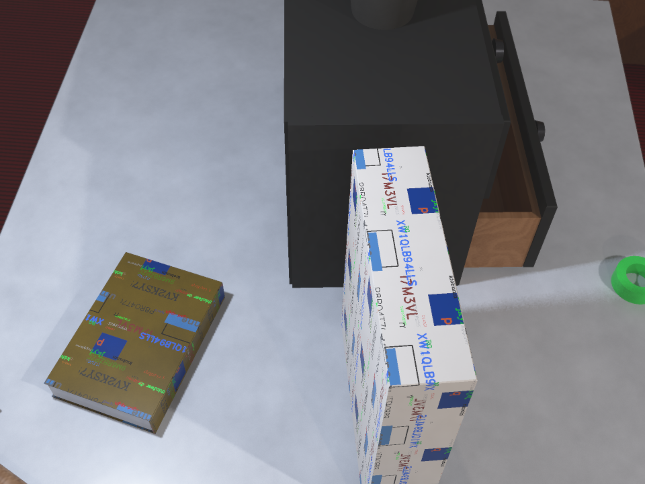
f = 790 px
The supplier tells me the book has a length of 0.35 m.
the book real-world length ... 0.35 m
